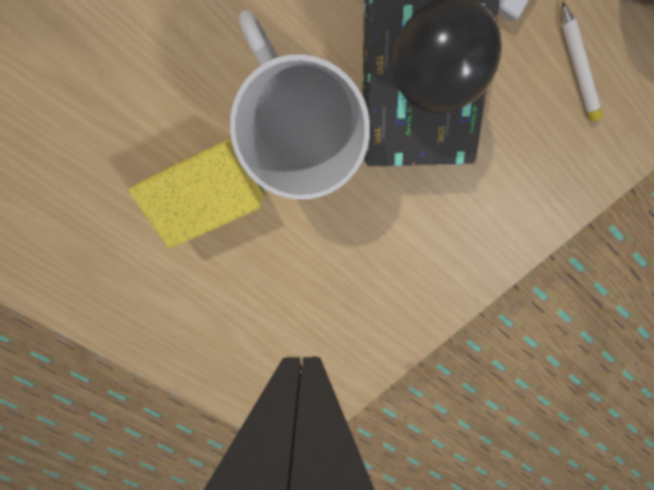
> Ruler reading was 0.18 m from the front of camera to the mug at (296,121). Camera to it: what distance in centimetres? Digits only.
18
